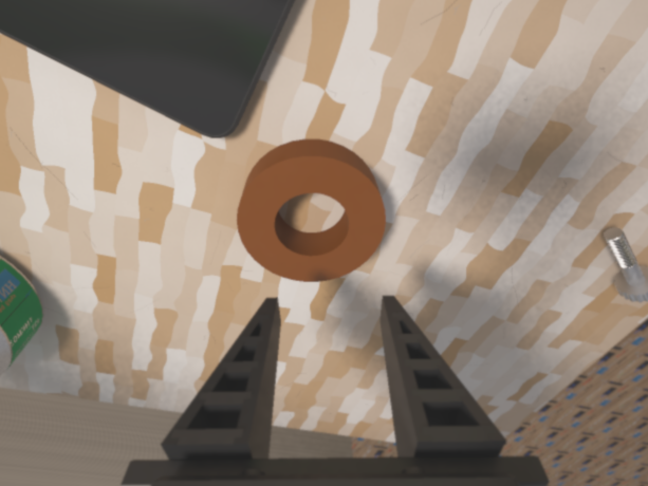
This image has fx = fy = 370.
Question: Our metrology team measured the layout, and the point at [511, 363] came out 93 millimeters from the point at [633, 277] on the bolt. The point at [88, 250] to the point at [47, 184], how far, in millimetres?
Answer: Straight line: 37 millimeters.

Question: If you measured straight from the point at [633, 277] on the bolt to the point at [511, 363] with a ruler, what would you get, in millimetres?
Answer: Straight line: 93 millimeters.

